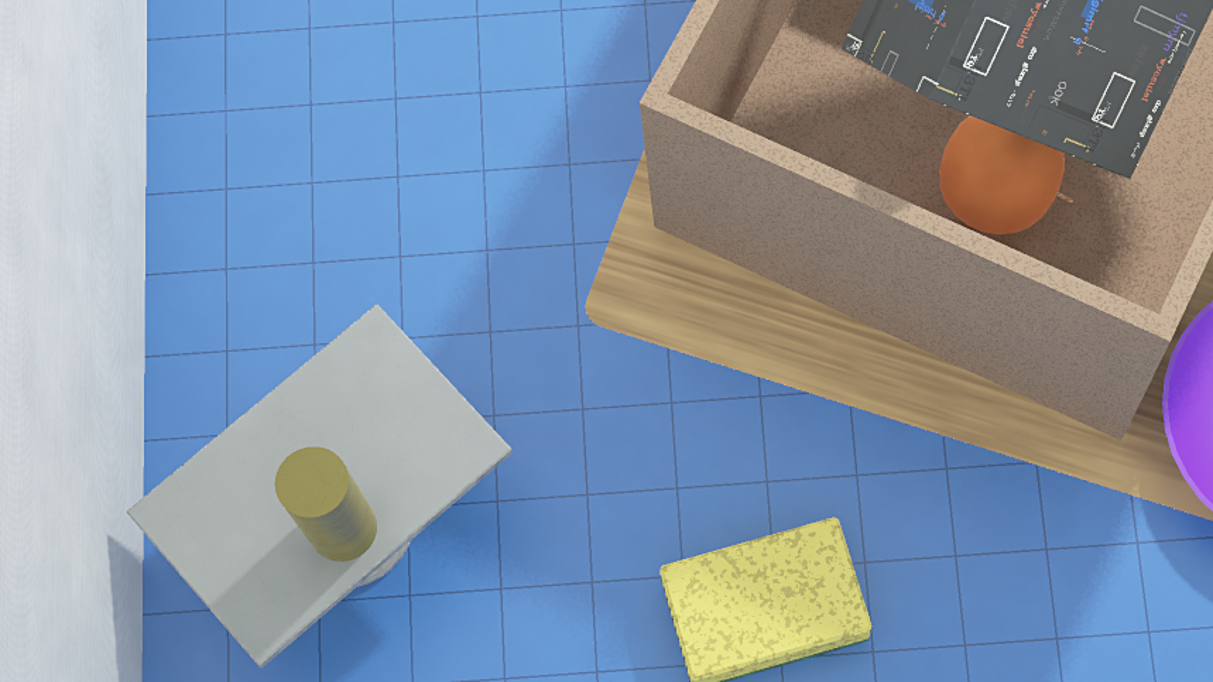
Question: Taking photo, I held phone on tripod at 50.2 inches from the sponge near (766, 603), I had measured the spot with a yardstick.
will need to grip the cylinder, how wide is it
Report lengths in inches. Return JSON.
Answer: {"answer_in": 1.4}

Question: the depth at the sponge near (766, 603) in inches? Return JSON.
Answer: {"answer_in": 50.2}

